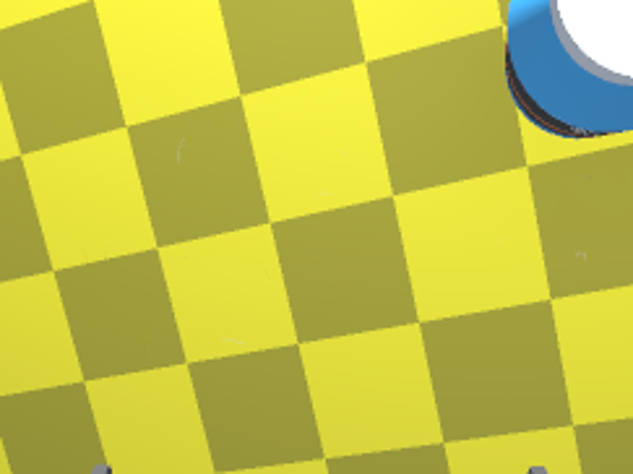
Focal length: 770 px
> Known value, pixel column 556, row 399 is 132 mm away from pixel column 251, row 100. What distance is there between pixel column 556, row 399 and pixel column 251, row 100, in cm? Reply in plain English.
The Euclidean distance from pixel column 556, row 399 to pixel column 251, row 100 measures 13.2 cm.
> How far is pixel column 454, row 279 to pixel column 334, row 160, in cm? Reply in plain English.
Between pixel column 454, row 279 and pixel column 334, row 160, the distance is 5.2 cm.
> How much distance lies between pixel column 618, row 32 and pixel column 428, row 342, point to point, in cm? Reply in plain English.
Measured in 3D, the distance from pixel column 618, row 32 to pixel column 428, row 342 is 13.7 cm.
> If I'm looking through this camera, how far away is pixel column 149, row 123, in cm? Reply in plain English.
Along the camera's viewing axis, pixel column 149, row 123 is 25.3 cm out.
